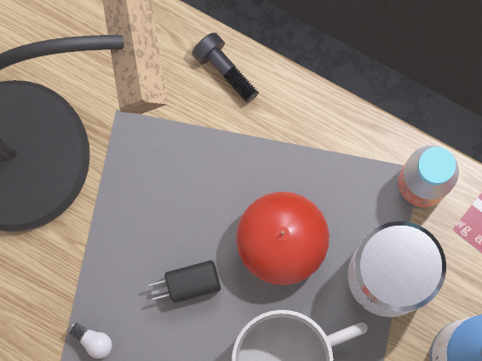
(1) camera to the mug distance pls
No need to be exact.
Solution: 1.07 metres.
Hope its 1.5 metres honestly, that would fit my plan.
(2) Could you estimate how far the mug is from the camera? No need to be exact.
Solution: 1.07 metres.
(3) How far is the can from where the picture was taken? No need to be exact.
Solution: 0.97 metres.
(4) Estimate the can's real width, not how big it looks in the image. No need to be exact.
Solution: 0.07 metres.
